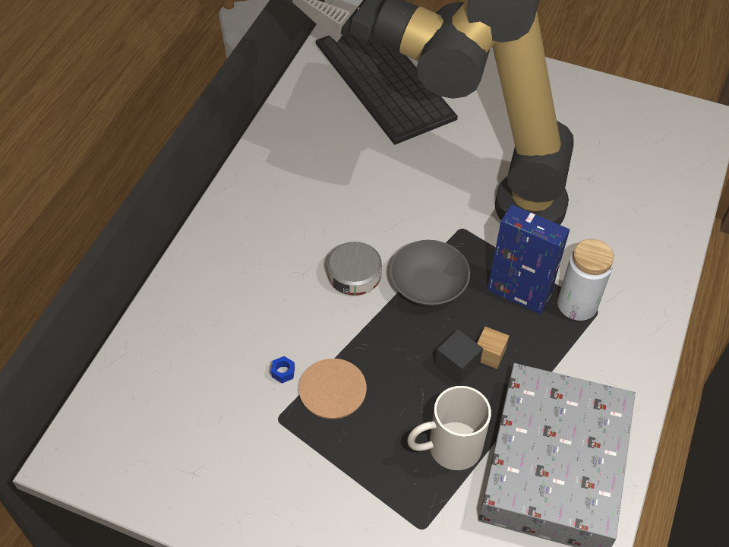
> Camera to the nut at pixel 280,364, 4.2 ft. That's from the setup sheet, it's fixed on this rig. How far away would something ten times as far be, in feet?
42
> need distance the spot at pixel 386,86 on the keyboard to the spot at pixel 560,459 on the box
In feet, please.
2.3
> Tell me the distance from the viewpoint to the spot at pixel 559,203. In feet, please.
4.7
